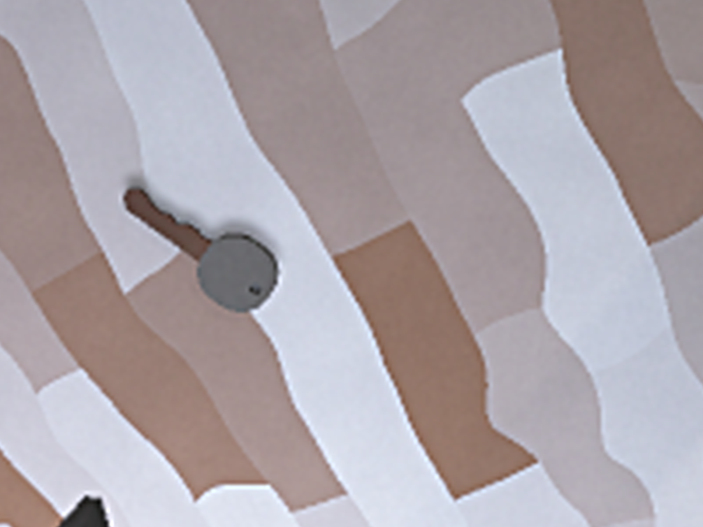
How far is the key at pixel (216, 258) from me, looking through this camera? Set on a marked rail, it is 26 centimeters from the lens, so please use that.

26 centimeters

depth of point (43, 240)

26.5 centimeters

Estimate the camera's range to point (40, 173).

25.6 centimeters

